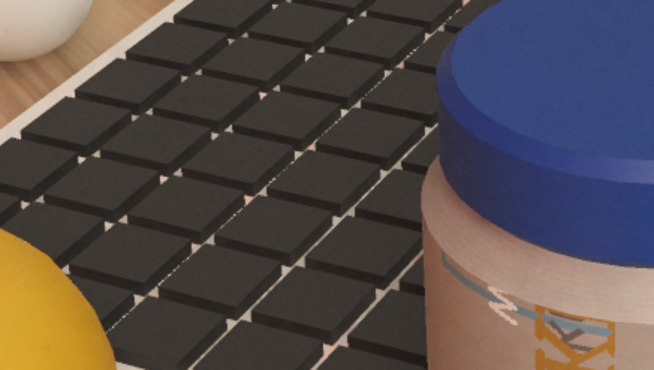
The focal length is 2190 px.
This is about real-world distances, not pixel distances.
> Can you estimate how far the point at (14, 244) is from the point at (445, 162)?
approx. 79 mm
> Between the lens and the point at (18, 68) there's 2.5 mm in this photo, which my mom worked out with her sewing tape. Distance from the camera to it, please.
2.5 mm can't be right. It looks like about 503 mm.
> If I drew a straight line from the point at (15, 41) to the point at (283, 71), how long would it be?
approx. 68 mm
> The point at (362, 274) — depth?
approx. 388 mm
